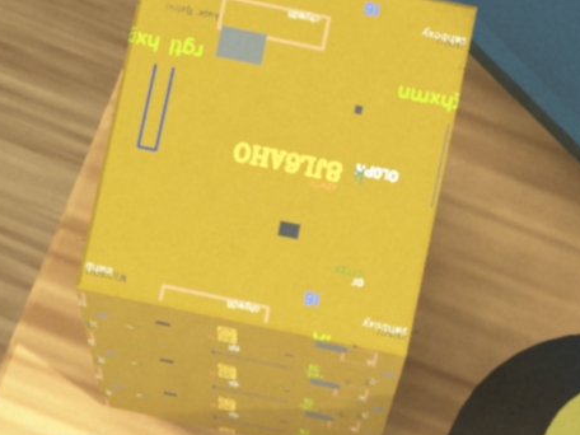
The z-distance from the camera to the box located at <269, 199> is 859 millimetres.
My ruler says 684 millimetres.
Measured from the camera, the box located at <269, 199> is 684 millimetres away.
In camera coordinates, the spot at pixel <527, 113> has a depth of 845 millimetres.
